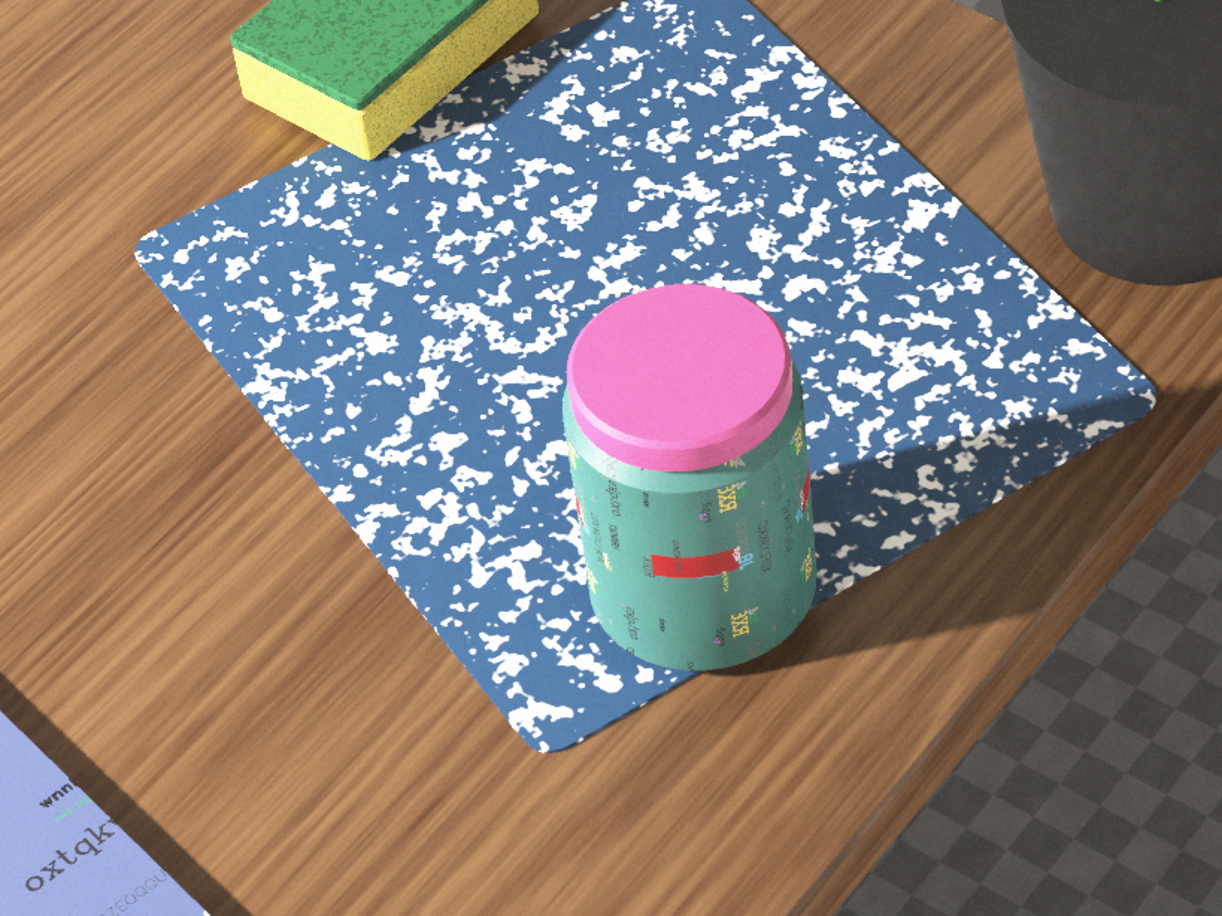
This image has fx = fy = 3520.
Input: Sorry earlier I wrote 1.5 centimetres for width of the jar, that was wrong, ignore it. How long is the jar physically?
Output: It comes to about 13.8 centimetres.
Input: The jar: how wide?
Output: Around 8 centimetres, I'd say.
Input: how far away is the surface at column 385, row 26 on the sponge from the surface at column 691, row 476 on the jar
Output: I'd say 34.5 centimetres.
